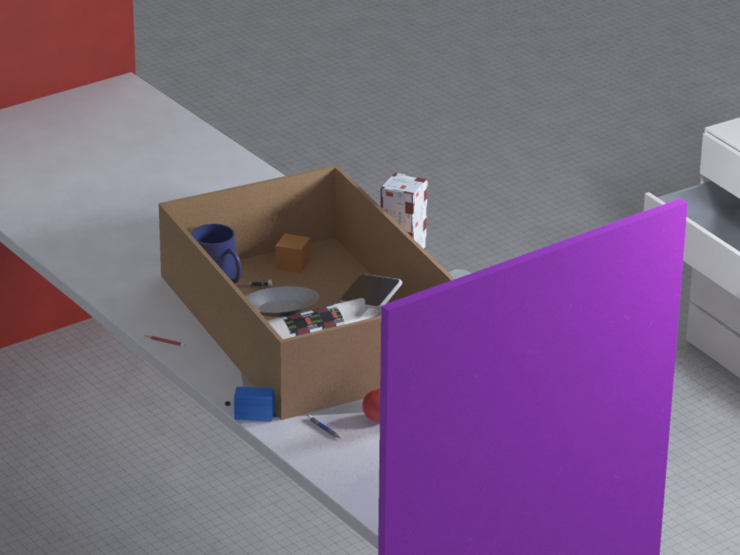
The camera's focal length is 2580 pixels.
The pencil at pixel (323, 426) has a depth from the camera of 4.8 m.
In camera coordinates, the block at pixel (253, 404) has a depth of 4.81 m.
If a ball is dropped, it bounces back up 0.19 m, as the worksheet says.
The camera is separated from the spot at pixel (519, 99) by 7.48 m.
